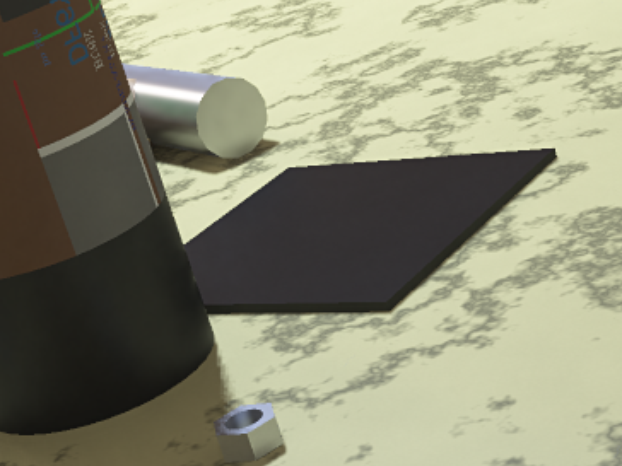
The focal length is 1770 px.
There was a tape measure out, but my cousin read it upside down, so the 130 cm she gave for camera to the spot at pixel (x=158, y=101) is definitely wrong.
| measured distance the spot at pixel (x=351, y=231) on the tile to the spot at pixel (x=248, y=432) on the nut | 11.9 cm |
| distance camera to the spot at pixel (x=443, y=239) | 45 cm |
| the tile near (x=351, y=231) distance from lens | 47.6 cm |
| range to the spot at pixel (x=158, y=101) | 59.7 cm |
